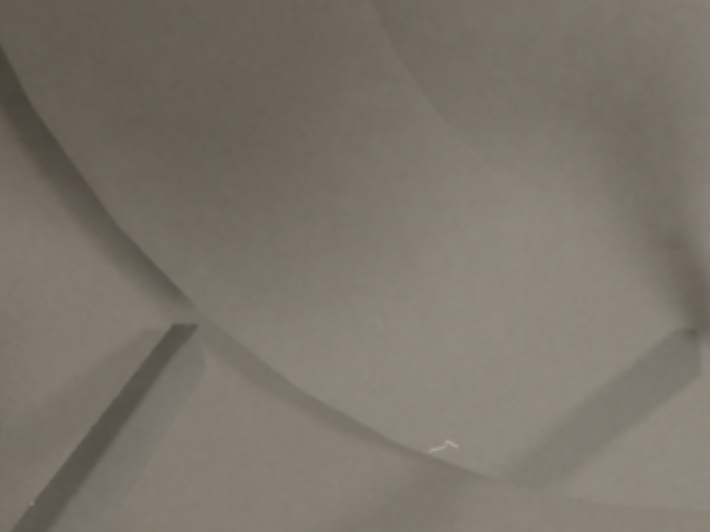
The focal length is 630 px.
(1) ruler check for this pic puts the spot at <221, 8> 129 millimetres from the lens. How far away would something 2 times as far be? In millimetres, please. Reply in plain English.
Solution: That comes to 258 millimetres.
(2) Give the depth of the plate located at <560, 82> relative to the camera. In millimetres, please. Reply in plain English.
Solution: Relative to the camera, the plate located at <560, 82> sits at a depth of 133 millimetres.
